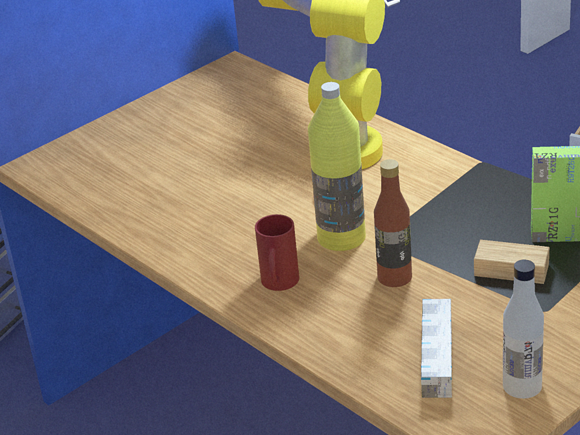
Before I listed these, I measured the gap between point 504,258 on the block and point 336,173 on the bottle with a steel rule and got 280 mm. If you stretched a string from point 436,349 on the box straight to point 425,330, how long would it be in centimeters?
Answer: Straight line: 4 cm.
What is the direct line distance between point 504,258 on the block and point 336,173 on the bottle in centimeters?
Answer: Based on your figure, 28 cm.
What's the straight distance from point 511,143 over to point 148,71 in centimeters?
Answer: Straight line: 116 cm.
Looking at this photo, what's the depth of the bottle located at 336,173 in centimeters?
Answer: That's 204 cm.
